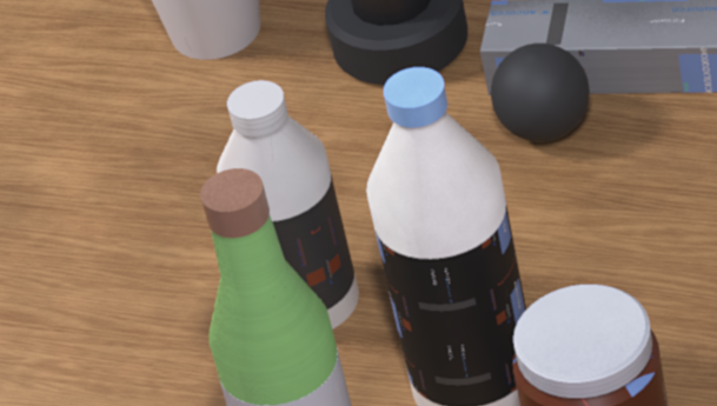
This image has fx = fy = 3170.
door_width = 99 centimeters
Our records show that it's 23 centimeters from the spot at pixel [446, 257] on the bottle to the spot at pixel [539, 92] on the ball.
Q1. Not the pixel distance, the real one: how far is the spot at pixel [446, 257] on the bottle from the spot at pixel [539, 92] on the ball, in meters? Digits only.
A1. 0.23

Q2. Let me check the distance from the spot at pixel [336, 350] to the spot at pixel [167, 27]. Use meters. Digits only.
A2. 0.43

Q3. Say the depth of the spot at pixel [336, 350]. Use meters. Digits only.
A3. 1.59

